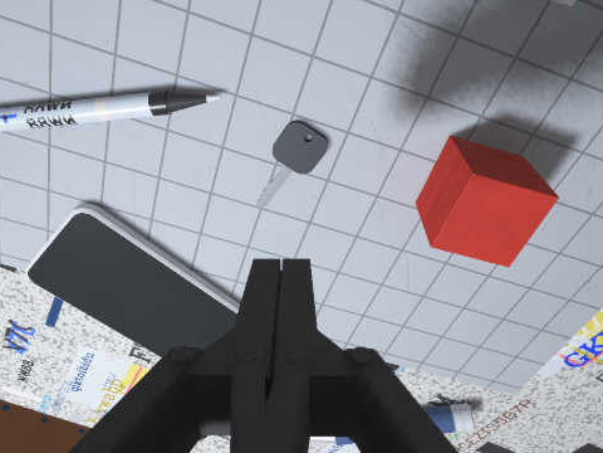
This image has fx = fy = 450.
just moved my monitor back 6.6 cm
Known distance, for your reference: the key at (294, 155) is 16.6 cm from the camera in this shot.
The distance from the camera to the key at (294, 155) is 16.6 cm.
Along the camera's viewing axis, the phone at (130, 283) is 19.9 cm out.
